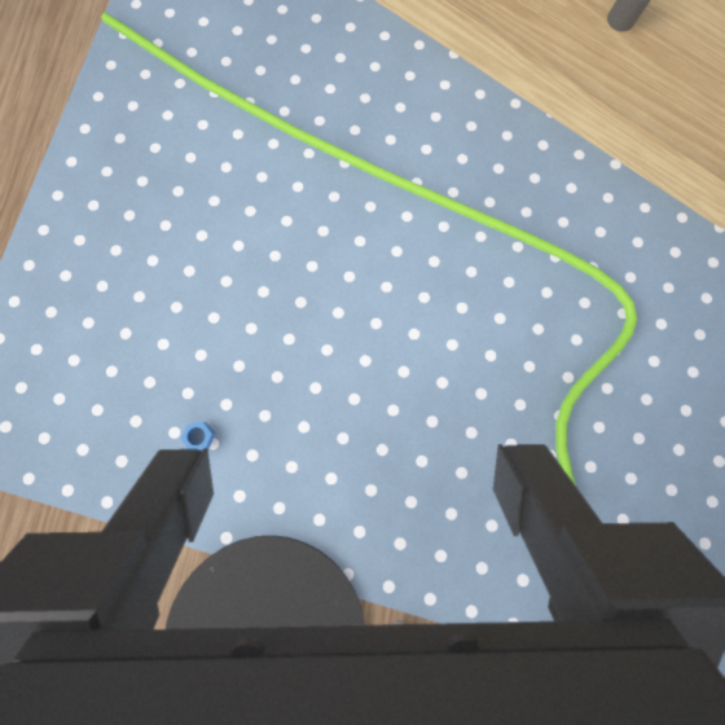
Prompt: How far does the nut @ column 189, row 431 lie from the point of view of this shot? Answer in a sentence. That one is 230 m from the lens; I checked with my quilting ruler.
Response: 230 m can't be right. It looks like about 230 millimeters.

